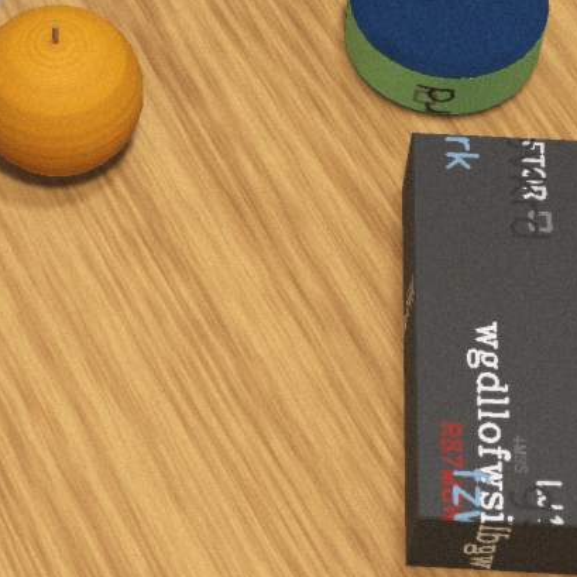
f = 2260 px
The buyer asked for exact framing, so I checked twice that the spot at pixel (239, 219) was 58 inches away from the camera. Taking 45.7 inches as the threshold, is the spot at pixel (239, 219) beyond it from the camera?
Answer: Yes.
